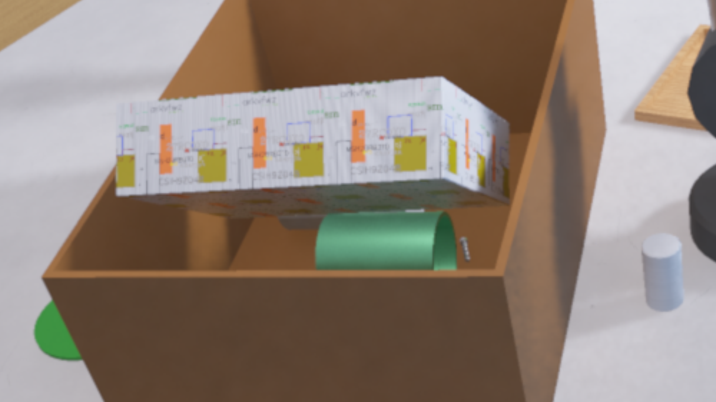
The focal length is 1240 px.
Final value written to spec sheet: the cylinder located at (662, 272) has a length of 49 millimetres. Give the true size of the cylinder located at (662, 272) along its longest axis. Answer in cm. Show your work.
Actual size ~ 4.9 cm (your figure)
No estimate is needed, so the answer is 4.9 cm.
